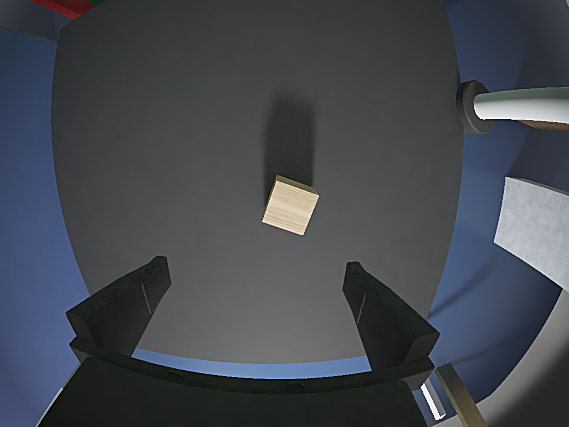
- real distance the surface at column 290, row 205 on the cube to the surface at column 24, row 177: 516 mm.
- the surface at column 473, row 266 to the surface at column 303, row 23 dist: 1625 mm.
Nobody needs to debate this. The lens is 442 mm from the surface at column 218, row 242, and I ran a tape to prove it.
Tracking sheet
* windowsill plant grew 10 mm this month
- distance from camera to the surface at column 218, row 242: 442 mm.
